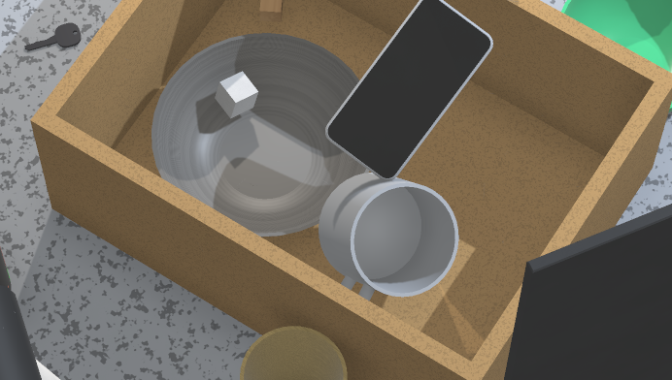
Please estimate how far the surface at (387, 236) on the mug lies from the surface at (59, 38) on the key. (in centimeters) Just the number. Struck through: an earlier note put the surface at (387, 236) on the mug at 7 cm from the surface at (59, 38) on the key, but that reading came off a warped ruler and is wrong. 34
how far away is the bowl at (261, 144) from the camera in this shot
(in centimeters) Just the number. 211
